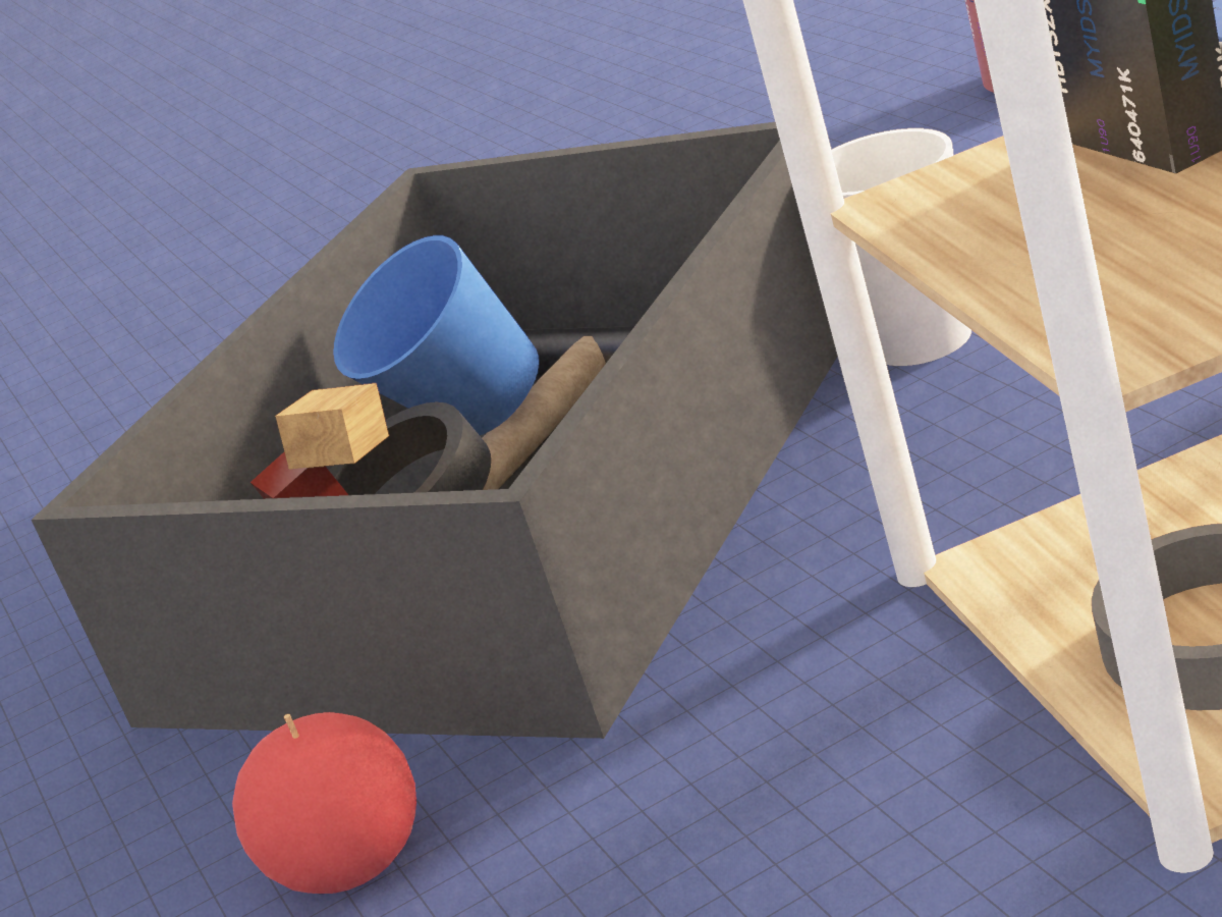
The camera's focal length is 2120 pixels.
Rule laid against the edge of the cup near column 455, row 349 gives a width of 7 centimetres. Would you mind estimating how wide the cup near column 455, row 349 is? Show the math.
Physical size ≈ 7.0 cm (as stated)
No estimate is needed, so the answer is 7.0 cm.
